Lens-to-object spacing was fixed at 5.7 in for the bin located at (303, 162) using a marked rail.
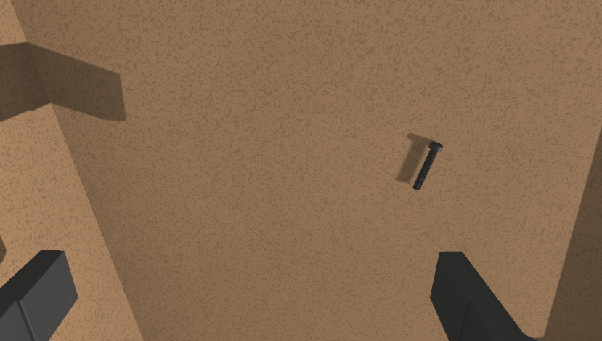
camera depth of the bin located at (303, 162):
5.7 in
